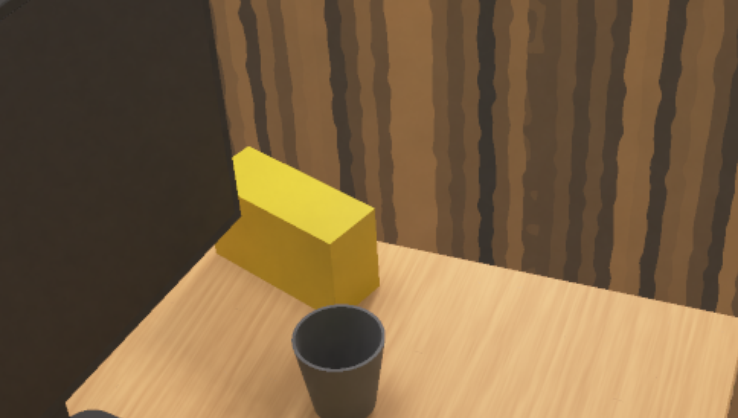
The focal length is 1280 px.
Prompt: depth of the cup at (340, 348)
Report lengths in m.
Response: 1.14

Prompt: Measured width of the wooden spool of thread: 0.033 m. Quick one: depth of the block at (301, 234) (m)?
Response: 1.178

